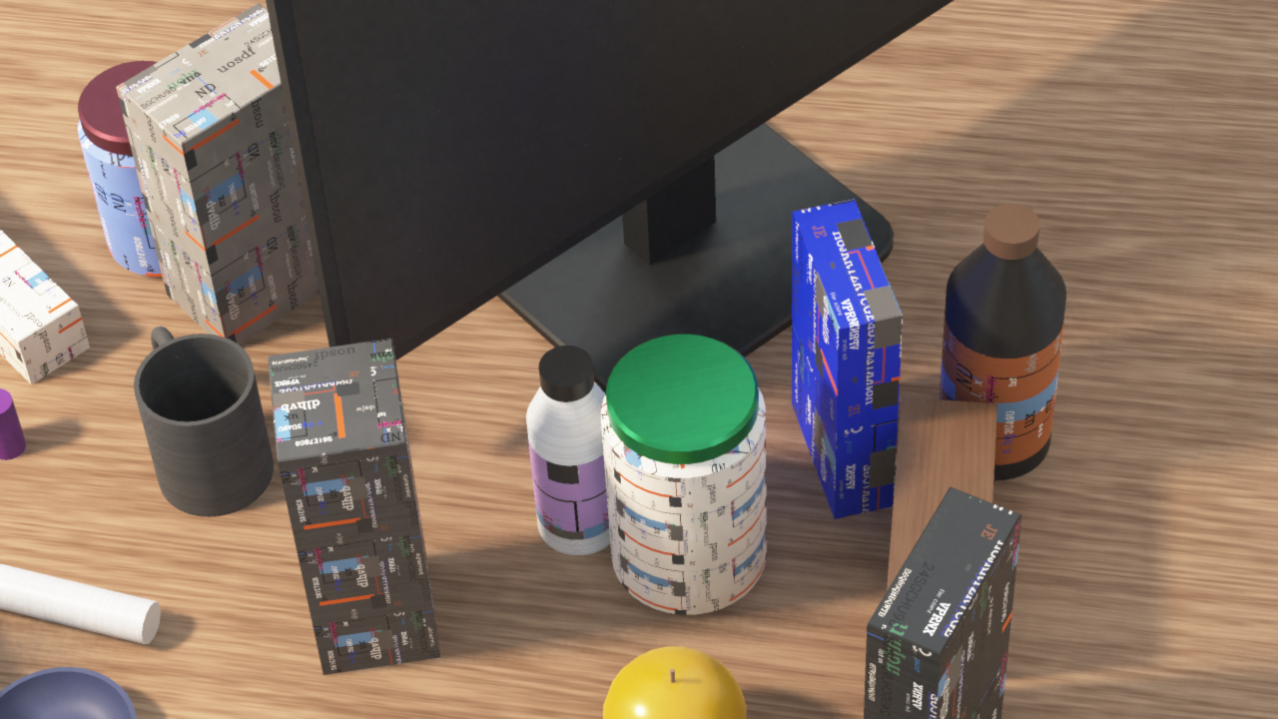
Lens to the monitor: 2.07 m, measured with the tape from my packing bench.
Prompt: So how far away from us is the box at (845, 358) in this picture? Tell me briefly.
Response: 1.97 m.

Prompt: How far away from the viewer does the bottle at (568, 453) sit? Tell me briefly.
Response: The camera is 2.01 m from the bottle at (568, 453).

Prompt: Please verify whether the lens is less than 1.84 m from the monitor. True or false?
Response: false

